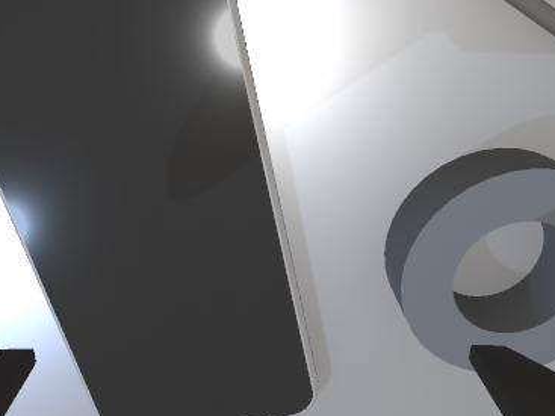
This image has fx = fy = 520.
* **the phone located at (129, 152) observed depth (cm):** 12.9
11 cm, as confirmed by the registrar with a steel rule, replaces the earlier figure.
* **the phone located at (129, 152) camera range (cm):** 11
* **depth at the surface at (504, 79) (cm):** 11.4
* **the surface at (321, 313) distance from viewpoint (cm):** 13.4
